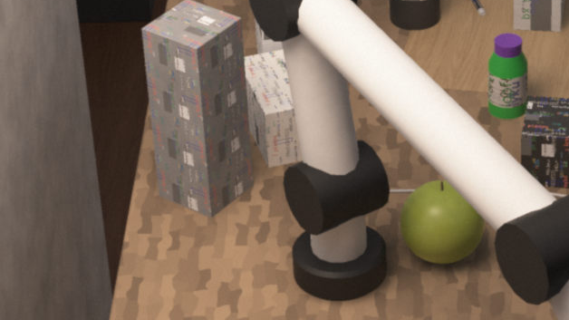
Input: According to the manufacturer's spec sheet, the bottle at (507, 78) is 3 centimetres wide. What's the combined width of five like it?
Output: 15 centimetres
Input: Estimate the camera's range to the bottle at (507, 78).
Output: ~163 centimetres
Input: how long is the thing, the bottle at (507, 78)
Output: ~7 centimetres
